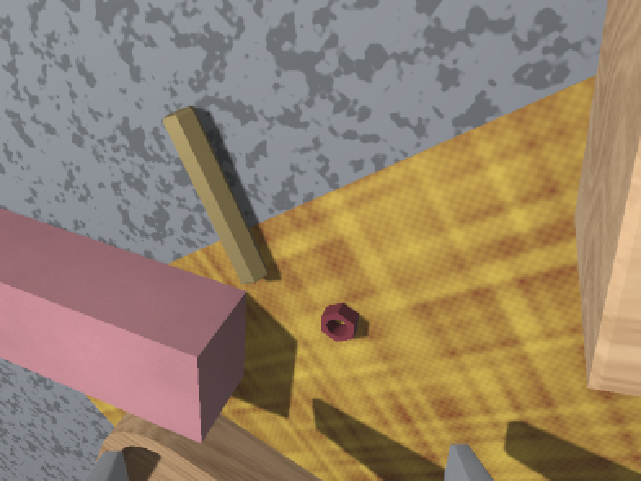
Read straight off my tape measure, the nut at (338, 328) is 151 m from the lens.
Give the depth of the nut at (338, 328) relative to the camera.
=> 151 m can't be right. It looks like about 151 mm.
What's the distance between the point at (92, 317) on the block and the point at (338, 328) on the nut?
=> around 70 mm
